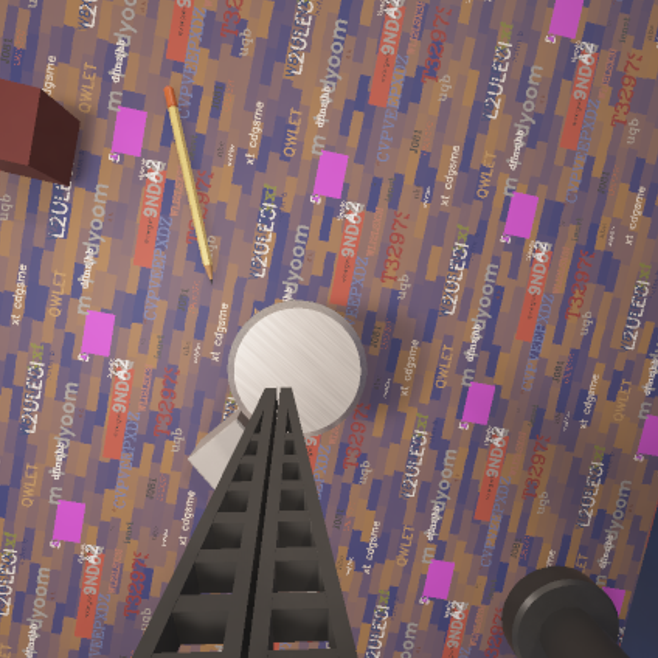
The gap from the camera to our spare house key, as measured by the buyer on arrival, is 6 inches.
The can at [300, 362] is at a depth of 9 inches.
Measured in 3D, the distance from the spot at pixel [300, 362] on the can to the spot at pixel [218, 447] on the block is 4 inches.
